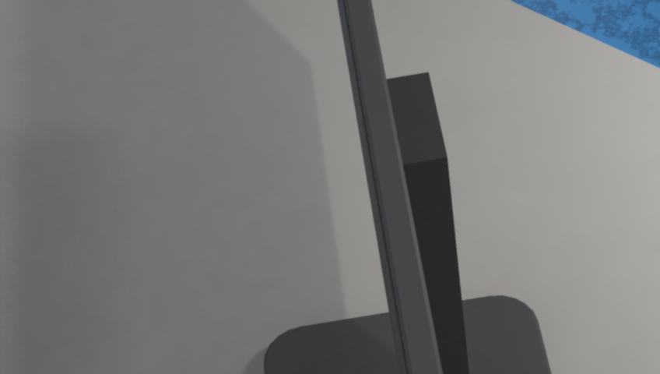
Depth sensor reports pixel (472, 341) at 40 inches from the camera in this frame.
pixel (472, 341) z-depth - 40 inches
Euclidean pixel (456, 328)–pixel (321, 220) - 12.5 inches
